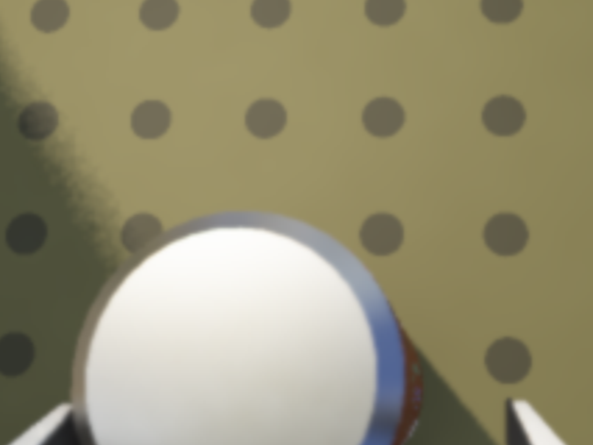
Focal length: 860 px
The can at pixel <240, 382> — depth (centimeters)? 13.3 cm
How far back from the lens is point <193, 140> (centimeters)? 28.6 cm
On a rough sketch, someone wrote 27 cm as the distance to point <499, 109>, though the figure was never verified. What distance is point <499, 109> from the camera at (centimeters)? 27.1 cm
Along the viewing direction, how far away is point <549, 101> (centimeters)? 26.9 cm
